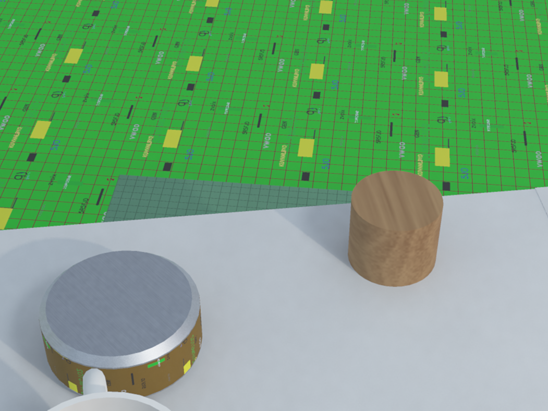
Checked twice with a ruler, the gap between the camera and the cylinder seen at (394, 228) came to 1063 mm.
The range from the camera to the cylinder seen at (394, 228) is 1063 mm.
